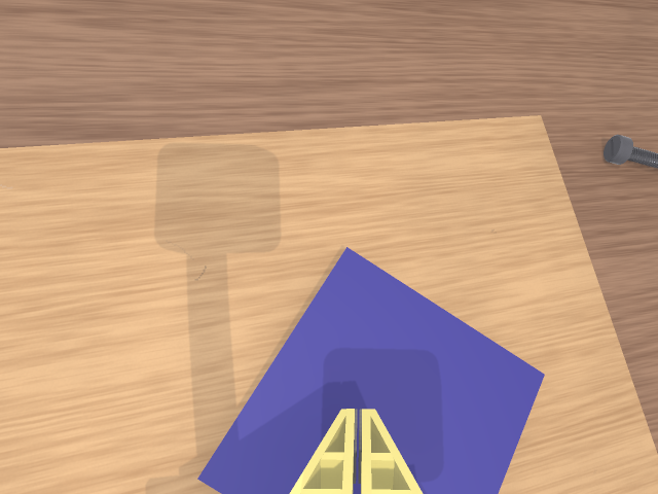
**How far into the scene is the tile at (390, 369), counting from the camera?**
About 7.7 inches.

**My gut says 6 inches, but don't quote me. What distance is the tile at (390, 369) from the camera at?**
About 7.7 inches.

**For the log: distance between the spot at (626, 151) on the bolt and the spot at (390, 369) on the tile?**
About 6.9 inches.

